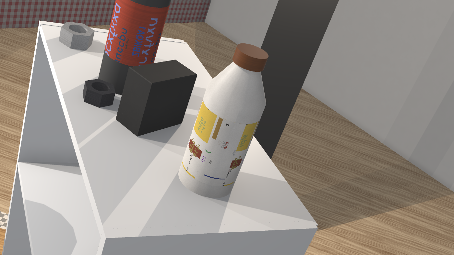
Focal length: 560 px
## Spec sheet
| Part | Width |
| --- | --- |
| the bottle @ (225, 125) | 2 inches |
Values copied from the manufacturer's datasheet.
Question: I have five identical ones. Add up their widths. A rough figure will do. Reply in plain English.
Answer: Going by the figure you gave, it's 10 inches.

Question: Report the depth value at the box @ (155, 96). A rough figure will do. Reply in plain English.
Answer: Measured from the camera, the box @ (155, 96) is 21 inches away.

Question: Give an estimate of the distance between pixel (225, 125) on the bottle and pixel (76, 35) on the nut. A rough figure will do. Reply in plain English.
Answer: The vector from pixel (225, 125) on the bottle to pixel (76, 35) on the nut has a length of 11 inches.

